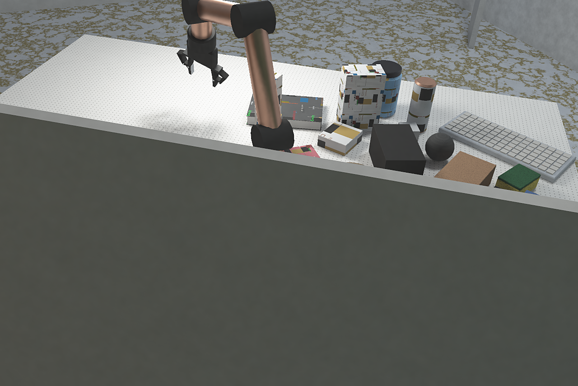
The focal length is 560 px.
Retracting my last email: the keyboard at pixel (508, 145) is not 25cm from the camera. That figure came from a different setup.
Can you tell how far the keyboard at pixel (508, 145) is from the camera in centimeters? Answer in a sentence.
I'd estimate 137 cm.

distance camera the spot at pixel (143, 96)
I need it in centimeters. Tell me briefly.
Close to 151 cm.

